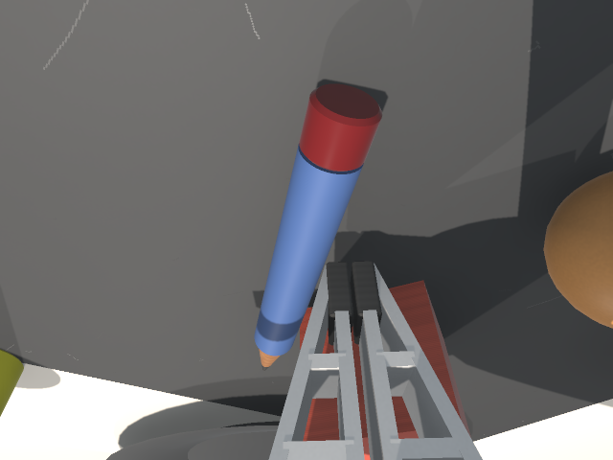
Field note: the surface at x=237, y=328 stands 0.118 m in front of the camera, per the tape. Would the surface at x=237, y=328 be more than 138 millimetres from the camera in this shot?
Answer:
no
